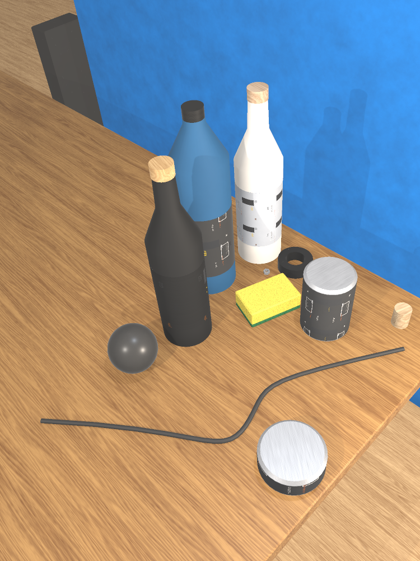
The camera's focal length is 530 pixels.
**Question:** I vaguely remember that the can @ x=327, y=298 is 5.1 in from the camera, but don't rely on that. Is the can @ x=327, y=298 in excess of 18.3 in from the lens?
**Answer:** Yes

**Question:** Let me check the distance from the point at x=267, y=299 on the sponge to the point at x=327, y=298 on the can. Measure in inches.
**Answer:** 4.7 in

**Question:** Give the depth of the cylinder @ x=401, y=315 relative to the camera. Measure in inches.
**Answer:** 30.7 in

